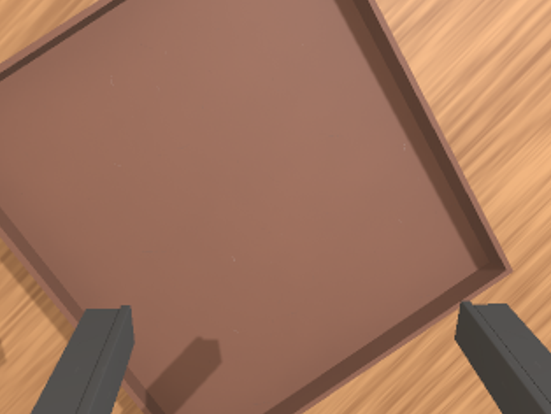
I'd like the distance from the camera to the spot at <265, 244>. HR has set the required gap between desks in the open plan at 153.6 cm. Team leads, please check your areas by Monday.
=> 19.7 cm
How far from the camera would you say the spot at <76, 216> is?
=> 18 cm
